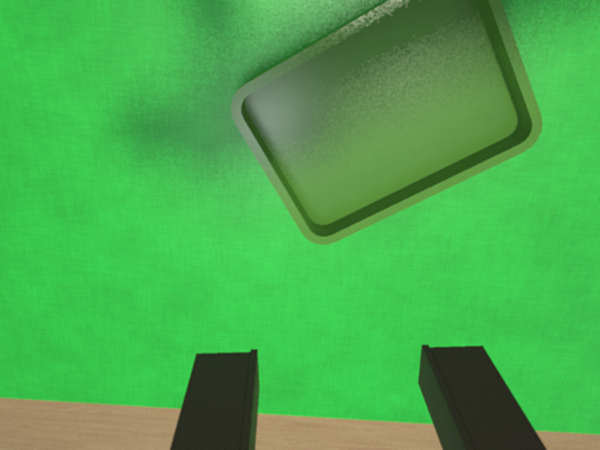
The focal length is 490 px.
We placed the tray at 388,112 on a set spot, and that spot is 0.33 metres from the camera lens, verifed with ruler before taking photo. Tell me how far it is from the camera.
0.33 metres.
